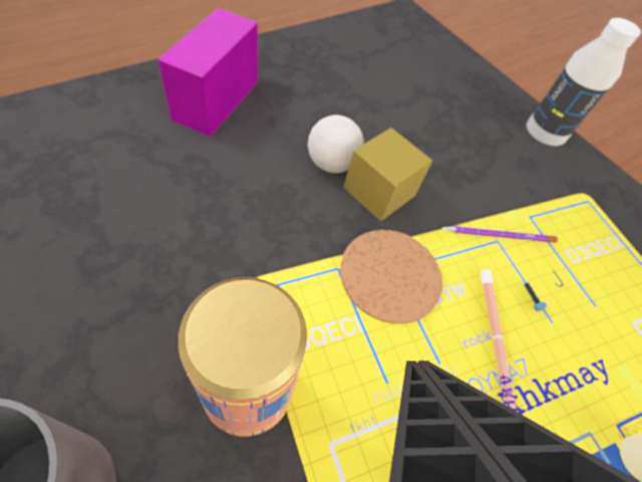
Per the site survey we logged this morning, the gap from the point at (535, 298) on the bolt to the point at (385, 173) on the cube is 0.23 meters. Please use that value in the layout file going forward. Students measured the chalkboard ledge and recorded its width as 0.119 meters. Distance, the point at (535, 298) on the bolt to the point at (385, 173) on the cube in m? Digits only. 0.23
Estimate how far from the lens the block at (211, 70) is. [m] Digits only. 0.515
